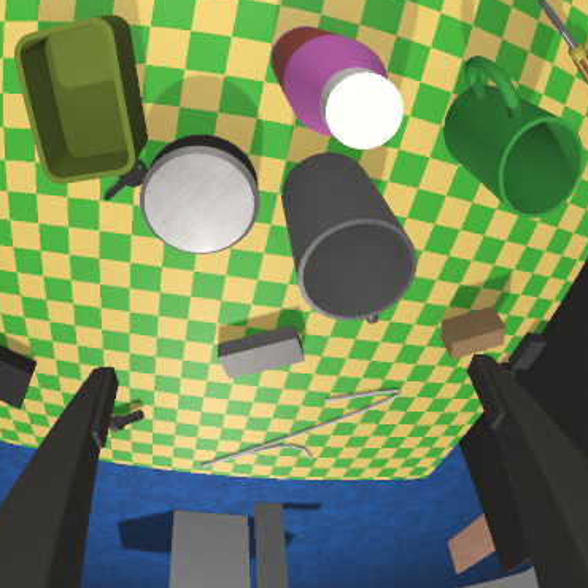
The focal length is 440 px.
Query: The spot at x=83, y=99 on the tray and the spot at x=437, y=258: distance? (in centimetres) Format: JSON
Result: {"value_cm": 32.3}
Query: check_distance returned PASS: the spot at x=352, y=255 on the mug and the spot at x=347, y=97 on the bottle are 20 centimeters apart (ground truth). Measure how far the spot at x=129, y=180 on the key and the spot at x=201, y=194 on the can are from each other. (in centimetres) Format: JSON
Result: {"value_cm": 7.1}
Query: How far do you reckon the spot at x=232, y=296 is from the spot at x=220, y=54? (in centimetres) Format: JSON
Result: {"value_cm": 22.5}
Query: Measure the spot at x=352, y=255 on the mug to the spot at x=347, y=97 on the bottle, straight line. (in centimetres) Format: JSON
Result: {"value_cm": 20}
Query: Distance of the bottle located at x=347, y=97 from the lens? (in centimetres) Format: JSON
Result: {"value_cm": 16}
